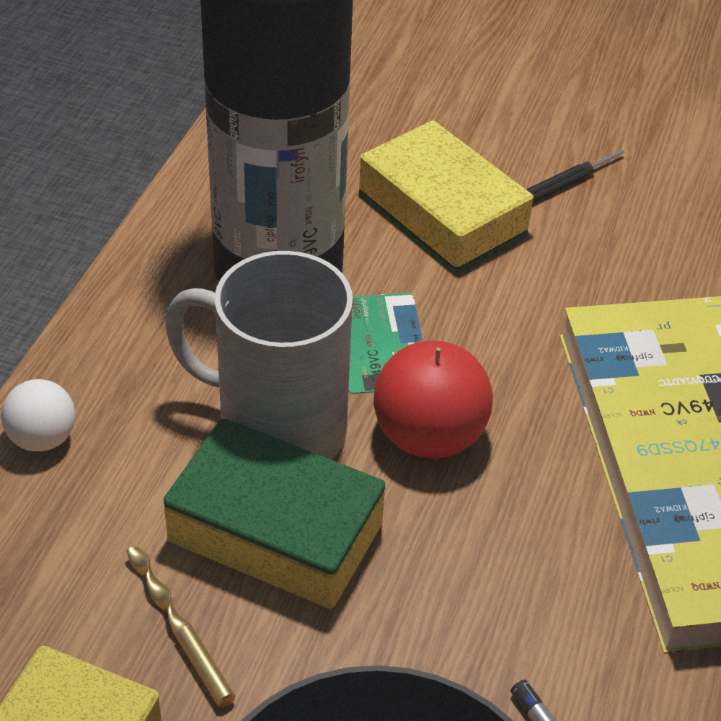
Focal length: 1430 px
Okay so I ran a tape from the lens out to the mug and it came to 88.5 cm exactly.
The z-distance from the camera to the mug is 88.5 cm.
